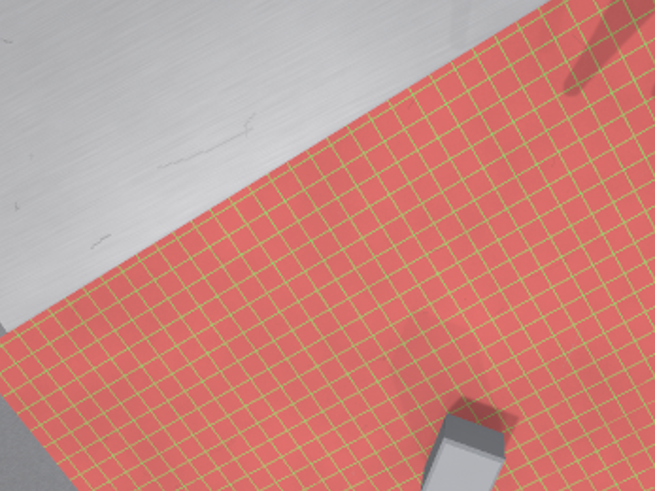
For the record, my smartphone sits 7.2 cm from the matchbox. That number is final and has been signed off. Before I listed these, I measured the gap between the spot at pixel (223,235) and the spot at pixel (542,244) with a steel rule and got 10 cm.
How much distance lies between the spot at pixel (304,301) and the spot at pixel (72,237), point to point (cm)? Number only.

7.6

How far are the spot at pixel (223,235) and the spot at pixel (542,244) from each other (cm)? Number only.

10

